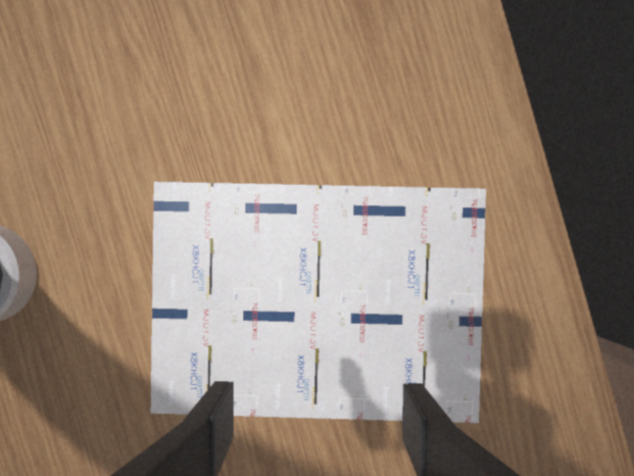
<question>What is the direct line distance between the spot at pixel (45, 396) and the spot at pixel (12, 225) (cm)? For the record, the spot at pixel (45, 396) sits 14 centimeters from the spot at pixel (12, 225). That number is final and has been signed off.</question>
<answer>14 centimeters</answer>
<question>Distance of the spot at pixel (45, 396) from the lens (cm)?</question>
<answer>25.5 centimeters</answer>
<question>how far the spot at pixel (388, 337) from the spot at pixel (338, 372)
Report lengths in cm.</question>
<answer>4.8 centimeters</answer>
